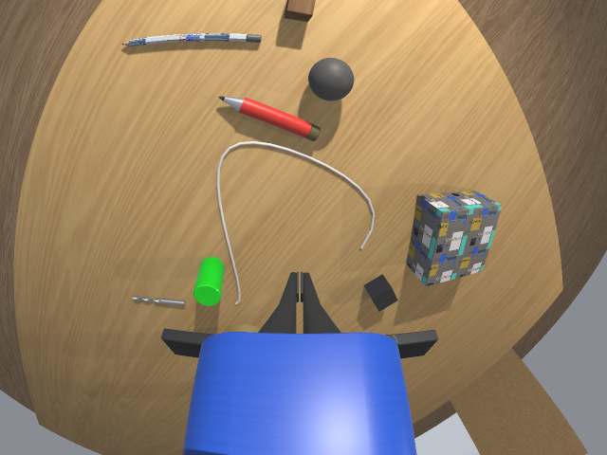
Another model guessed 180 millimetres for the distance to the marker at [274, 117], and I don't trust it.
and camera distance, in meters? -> 0.219 m.
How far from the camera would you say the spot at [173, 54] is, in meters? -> The depth is 0.187 m.
